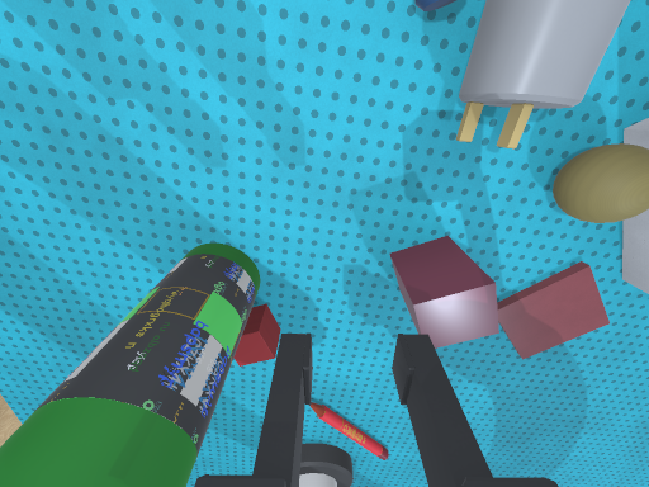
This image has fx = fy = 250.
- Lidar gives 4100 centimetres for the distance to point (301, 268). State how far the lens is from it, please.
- 4100 centimetres can't be right. It looks like about 17.9 centimetres.
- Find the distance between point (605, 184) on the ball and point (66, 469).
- 22 centimetres
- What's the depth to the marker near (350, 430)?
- 25.8 centimetres
